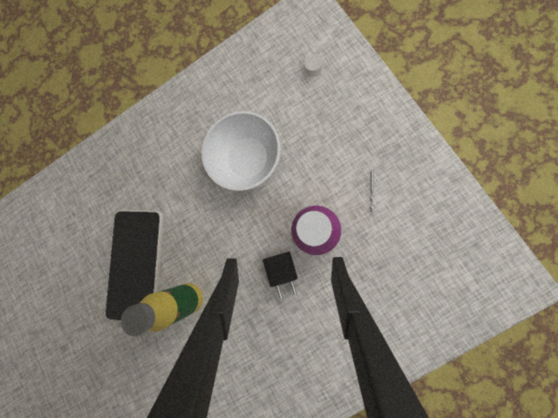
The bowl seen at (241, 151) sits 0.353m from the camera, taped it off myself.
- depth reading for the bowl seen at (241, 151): 0.353m
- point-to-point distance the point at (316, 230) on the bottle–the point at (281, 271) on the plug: 0.113m
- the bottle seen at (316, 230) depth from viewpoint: 0.213m
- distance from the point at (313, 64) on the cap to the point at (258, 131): 0.1m
